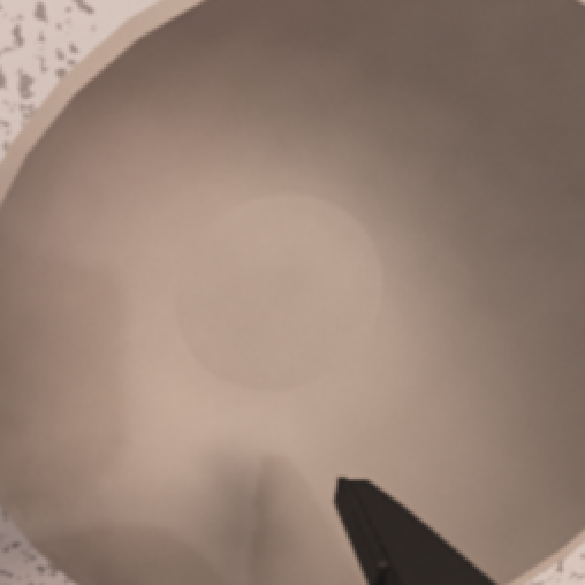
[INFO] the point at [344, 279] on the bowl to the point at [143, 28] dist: 3.8 in
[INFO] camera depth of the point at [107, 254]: 5 in
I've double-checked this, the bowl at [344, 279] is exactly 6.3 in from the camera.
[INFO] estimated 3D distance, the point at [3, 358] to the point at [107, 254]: 1.5 in
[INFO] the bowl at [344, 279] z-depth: 6.3 in
